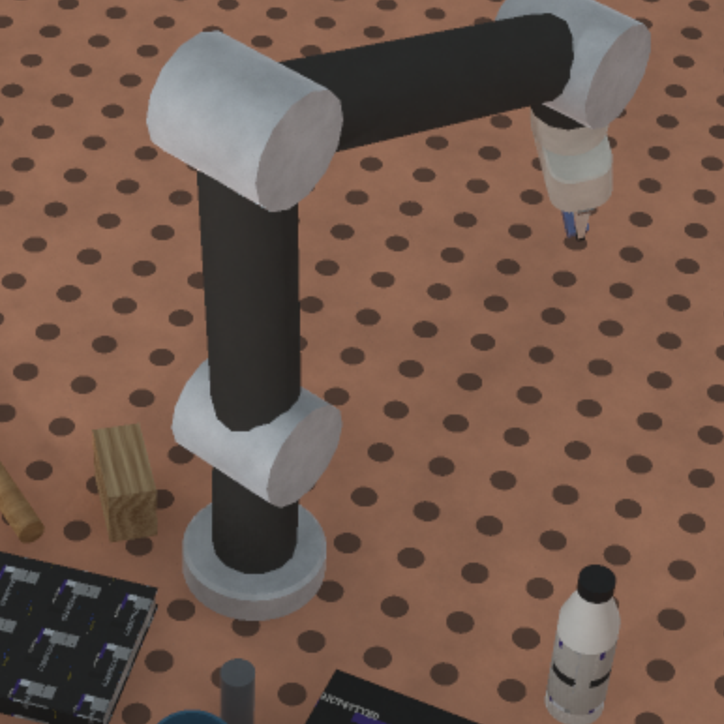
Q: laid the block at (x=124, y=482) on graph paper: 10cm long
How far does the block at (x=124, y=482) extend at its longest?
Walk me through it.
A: Actual size = 10.0 cm (from the question)
There's nothing to calculate: the length is 10.0 cm.
